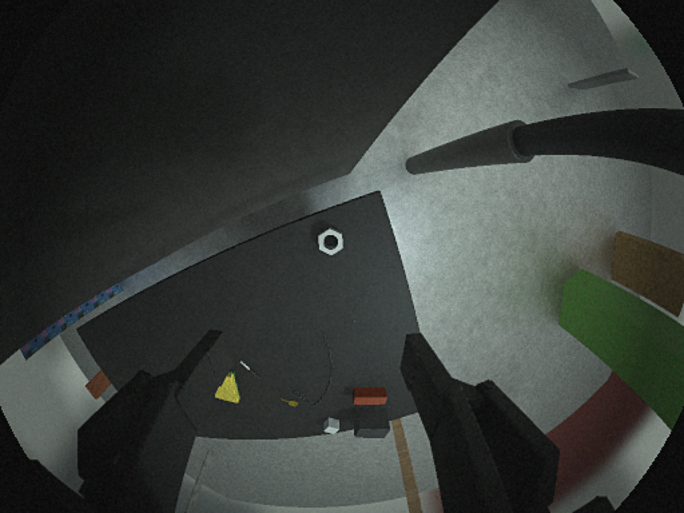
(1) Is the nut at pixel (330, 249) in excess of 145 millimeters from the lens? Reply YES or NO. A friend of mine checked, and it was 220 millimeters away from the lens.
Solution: YES.
